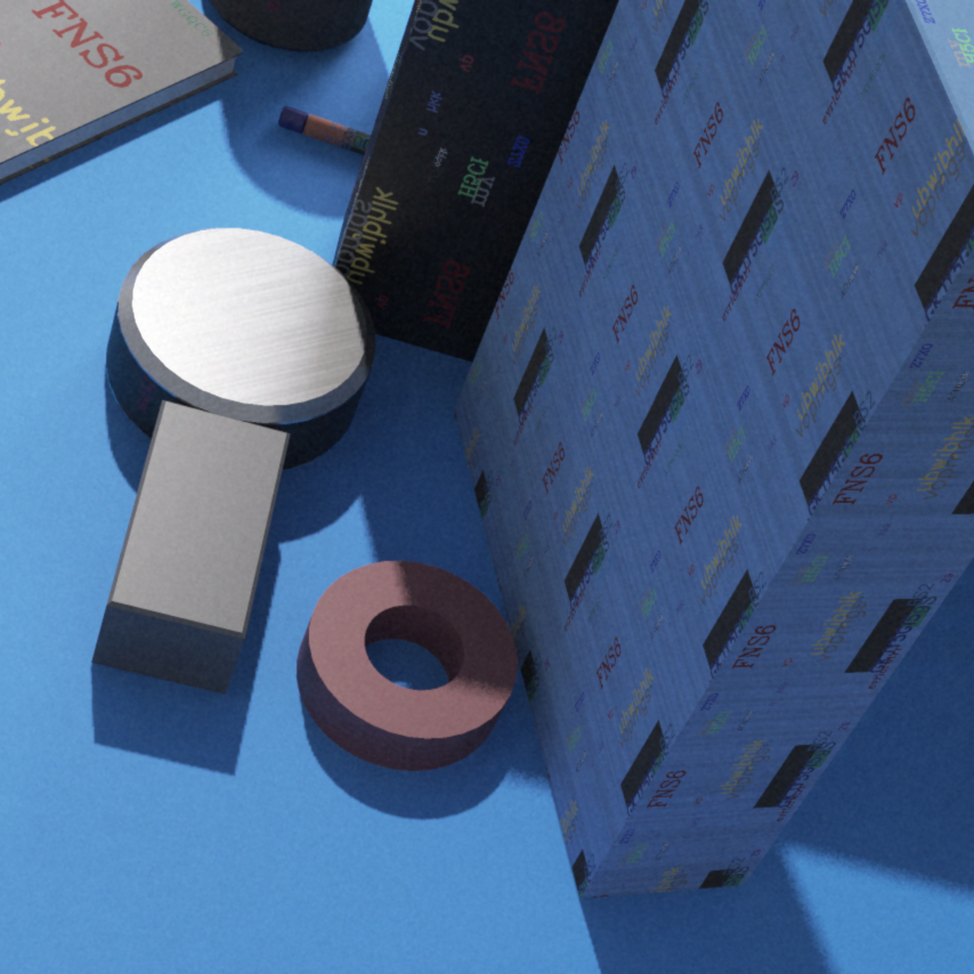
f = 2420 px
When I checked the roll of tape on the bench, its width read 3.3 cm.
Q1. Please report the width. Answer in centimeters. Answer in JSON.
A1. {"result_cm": 3.3}

